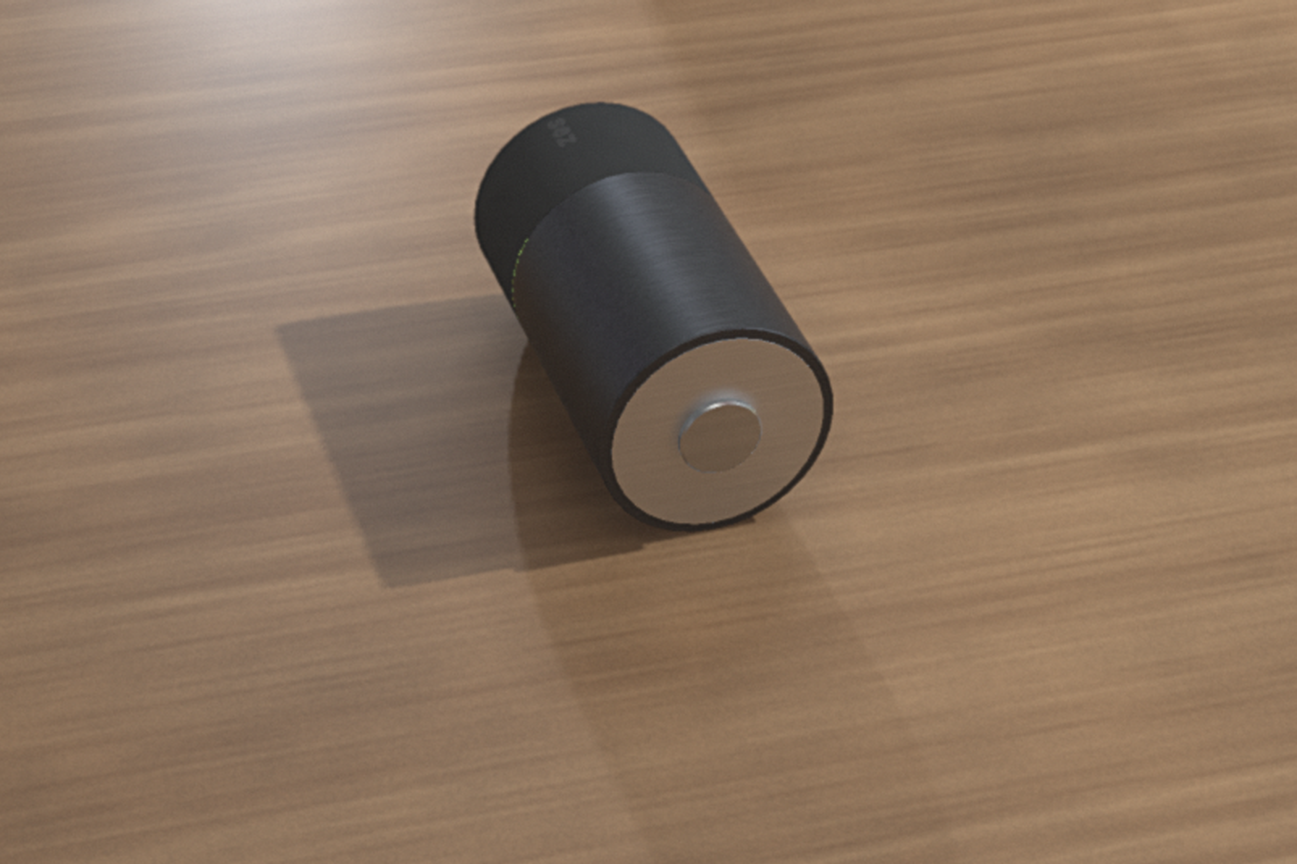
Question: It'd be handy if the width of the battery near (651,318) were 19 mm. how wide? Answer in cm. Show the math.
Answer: Depth ≈ 43.2 cm
Edges: (547, 376), (749, 255)
Apparent size = √((749 − 547)² + (376 − 255)²) = 235 px
Focal length ≈ 3180 px
Real size = depth × apparent size / focal length = 43.2 × 235 / 3180 = 3.2 cm
